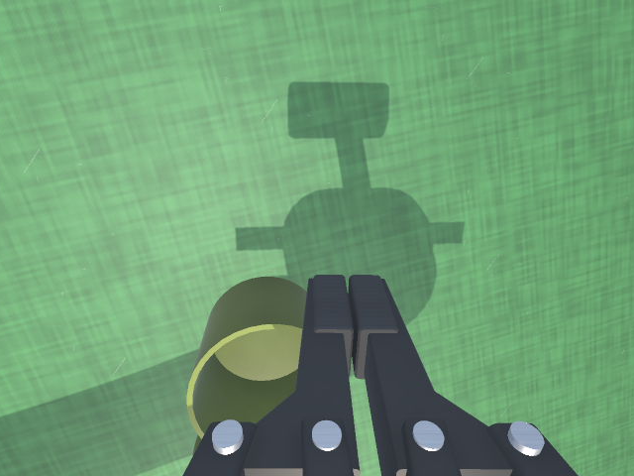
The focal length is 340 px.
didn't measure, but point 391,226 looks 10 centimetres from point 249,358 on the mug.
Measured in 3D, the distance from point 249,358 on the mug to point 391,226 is 15 centimetres.
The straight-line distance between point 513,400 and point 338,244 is 24 centimetres.
